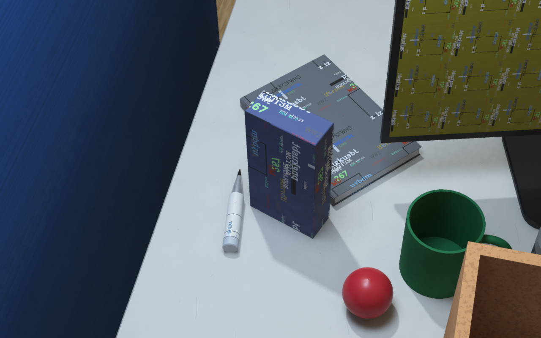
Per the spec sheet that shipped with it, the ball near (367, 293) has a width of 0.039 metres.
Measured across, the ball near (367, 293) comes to 0.039 metres.
